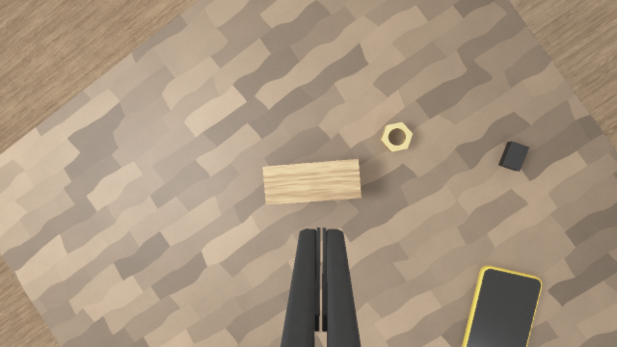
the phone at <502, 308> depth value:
414 mm
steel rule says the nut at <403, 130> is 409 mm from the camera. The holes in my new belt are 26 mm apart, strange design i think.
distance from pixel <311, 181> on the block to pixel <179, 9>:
1304 mm
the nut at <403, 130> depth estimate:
409 mm
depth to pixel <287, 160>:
440 mm
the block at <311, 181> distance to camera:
397 mm
